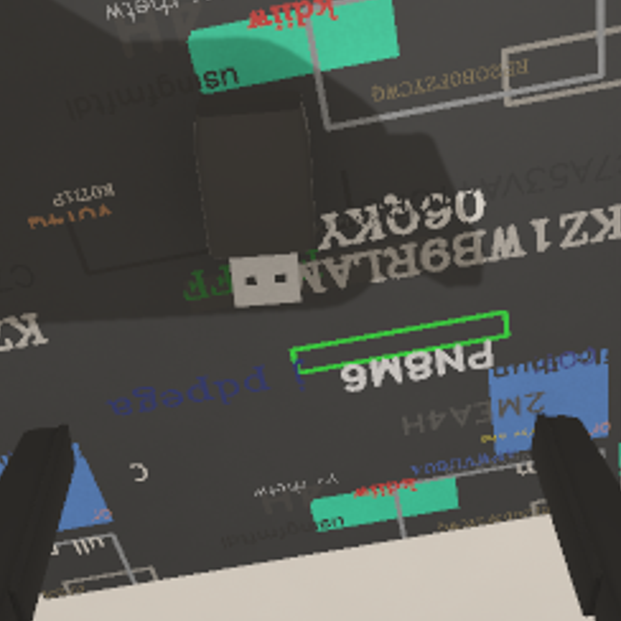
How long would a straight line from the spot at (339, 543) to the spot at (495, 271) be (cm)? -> 8.1 centimeters.
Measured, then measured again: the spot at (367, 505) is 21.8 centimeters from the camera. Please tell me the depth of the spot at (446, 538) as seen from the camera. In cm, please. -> 26.8 centimeters.
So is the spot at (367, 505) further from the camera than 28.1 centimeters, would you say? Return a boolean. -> False
